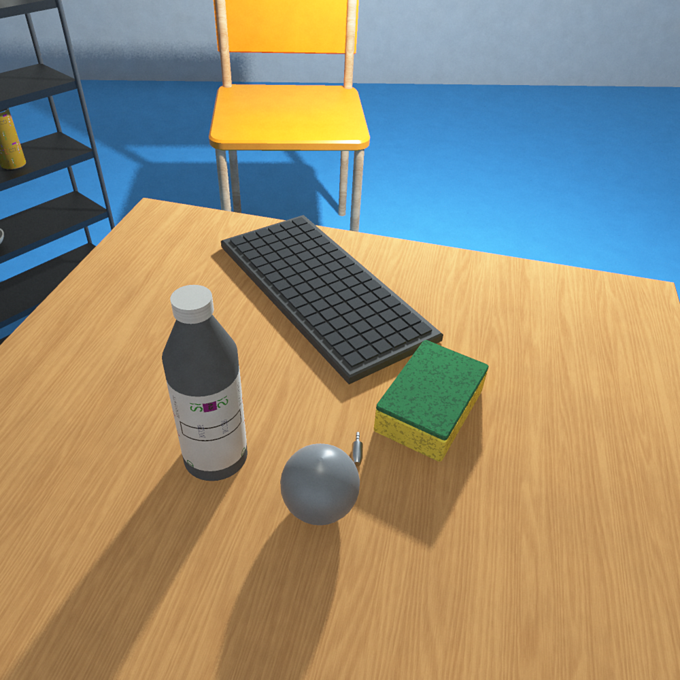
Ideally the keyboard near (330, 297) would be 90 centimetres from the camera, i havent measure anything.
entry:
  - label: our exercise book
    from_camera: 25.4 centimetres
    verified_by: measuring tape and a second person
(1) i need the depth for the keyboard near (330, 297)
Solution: ~73.3 centimetres
